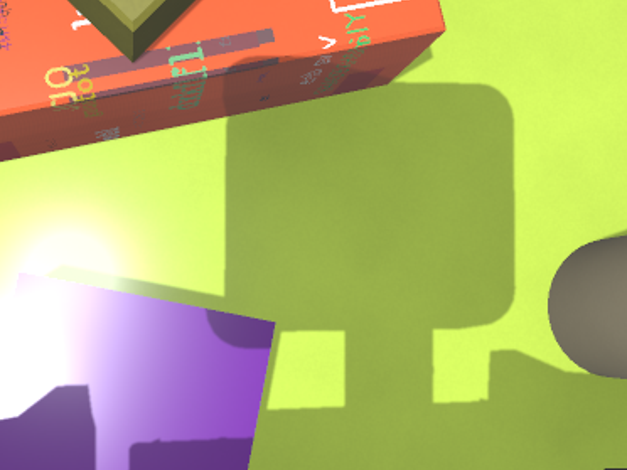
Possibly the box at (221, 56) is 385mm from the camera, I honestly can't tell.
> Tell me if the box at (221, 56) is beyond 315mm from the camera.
no
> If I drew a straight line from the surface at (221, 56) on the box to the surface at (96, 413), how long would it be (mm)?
Around 71mm, point to point.
